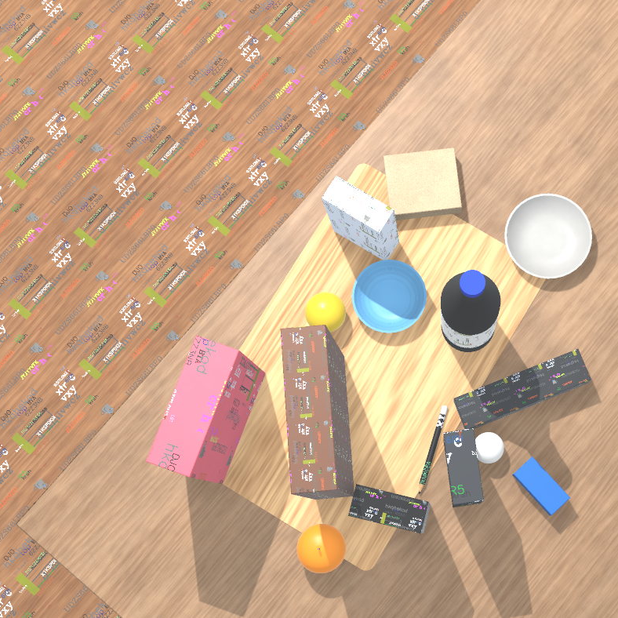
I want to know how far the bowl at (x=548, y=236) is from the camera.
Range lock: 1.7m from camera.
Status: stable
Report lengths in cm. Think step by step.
Distance from the camera ≈ 170.0 cm (your figure)
There's nothing to calculate: the depth is 170.0 cm.
